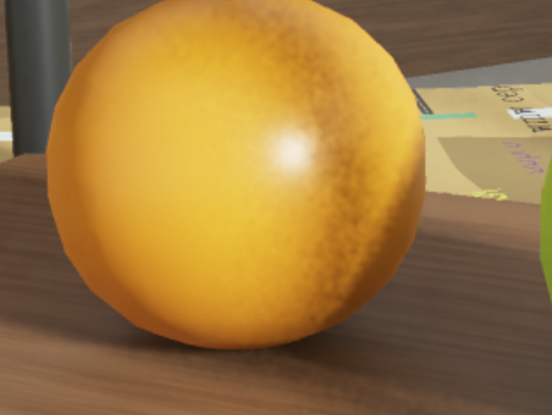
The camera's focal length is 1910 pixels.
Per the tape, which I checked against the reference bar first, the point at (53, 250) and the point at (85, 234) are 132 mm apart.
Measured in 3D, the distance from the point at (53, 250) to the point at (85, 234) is 132 mm.
